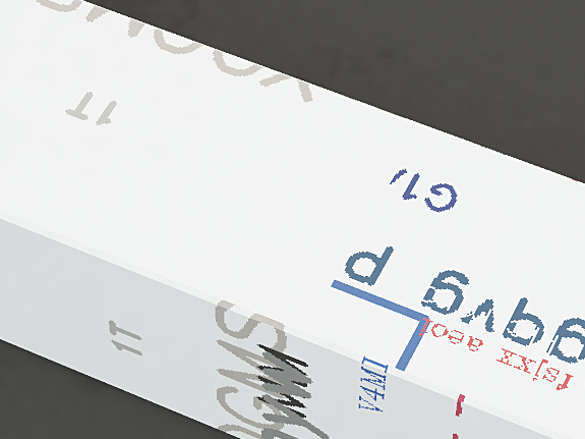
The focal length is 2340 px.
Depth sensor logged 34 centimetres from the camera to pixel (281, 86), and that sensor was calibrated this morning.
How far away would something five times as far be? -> 170 centimetres
